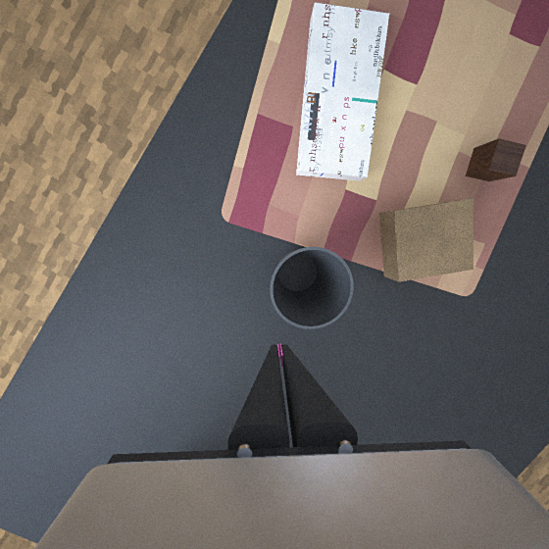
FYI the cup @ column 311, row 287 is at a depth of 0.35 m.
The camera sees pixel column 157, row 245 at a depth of 0.339 m.
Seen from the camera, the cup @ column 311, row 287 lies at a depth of 0.35 m.
